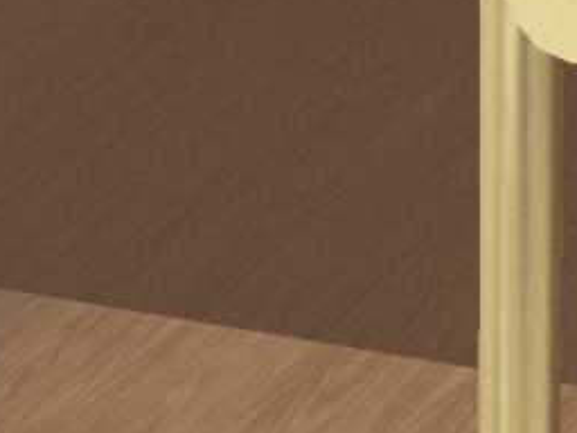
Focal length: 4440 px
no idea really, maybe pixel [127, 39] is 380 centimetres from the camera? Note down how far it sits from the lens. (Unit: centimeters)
325.6 centimetres
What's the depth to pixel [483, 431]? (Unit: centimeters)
46.6 centimetres
